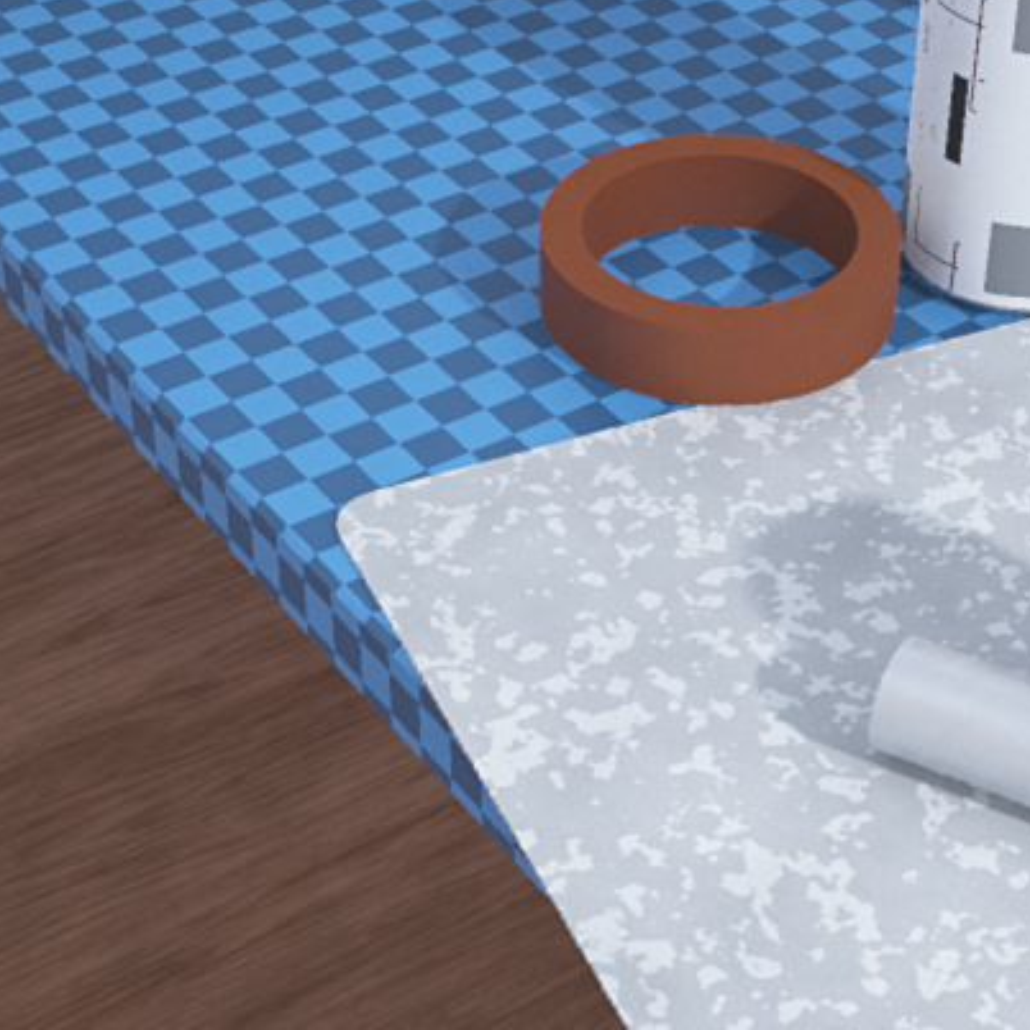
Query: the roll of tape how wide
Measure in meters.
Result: 0.096 metres.
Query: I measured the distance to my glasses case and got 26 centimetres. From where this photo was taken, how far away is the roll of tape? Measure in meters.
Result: 0.704 metres.
